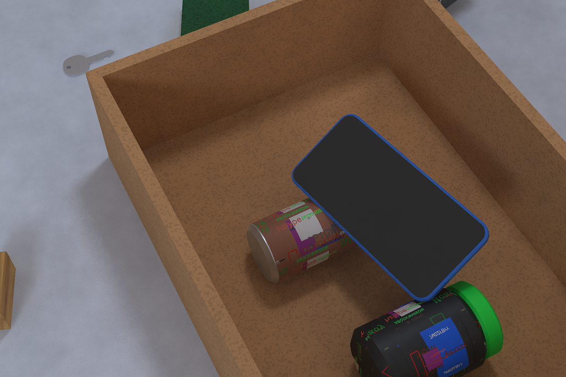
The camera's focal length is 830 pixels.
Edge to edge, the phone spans 7.6cm.
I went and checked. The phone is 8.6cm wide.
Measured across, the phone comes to 8.6cm.
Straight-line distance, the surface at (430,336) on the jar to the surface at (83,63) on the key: 50.6cm.
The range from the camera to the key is 94.8cm.
